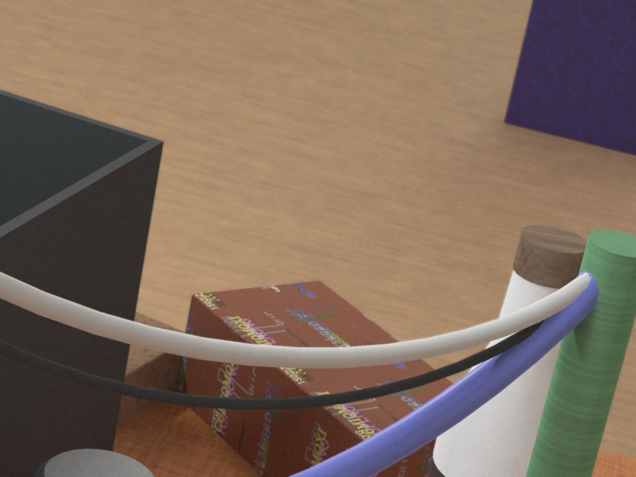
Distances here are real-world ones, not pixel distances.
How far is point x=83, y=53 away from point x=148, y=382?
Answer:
My estimate is 3147 mm.
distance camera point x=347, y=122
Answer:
Its depth is about 4086 mm.
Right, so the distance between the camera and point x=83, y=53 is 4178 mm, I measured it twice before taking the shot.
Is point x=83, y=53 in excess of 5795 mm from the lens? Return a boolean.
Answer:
False
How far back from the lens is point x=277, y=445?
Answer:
It's 1044 mm away.
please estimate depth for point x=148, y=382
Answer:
Depth: 1097 mm.
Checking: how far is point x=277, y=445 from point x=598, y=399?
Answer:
It comes to 451 mm.
